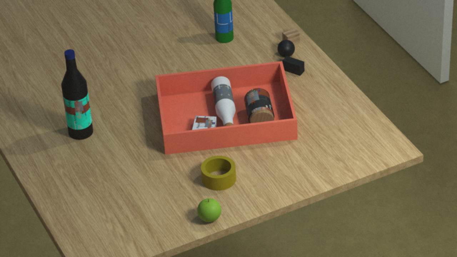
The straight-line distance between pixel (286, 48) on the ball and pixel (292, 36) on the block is 0.08 metres.
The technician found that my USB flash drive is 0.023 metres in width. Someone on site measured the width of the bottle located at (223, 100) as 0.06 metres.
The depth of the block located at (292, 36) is 4.87 metres.
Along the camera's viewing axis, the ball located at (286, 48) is 4.81 metres out.
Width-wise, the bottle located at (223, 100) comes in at 0.06 metres.
